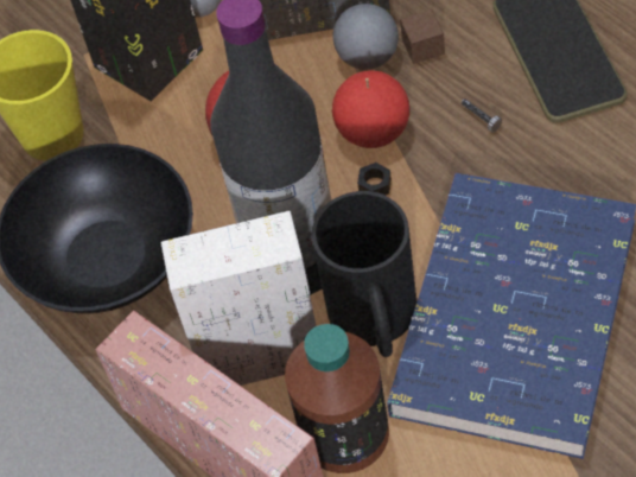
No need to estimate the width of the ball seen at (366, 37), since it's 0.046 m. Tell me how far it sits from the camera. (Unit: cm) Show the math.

Actual size ≈ 4.6 cm (from the question)
Edges: (332, 36), (398, 36)
Apparent size = 398 - 332 = 66 px
Focal length ≈ 1580 px
Depth = focal length * actual size / apparent size = 1580 * 4.6 / 66 = 110.1 cm
